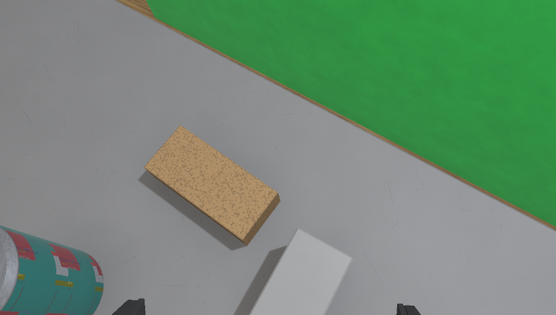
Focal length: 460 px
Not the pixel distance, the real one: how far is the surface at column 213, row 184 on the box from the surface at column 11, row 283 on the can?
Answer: 15.3cm
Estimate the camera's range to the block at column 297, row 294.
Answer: 31cm
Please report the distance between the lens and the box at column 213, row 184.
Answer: 37.4cm
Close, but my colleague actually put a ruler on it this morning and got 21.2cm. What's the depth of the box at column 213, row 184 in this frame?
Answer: 21.2cm
